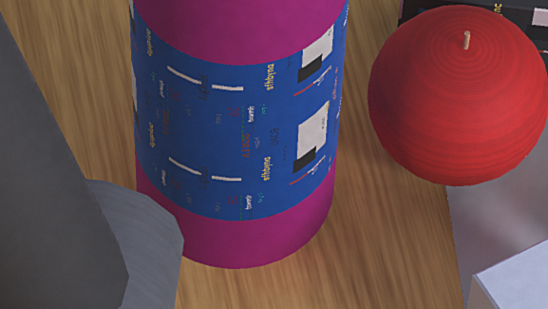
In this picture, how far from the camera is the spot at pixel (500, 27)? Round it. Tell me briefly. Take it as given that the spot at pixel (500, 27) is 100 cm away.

100 cm.

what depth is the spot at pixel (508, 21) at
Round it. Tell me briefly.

It's 101 cm away.

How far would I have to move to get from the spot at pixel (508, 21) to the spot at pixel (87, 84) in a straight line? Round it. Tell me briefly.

I get 17 cm.

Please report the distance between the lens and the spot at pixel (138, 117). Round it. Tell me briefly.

It's 97 cm away.

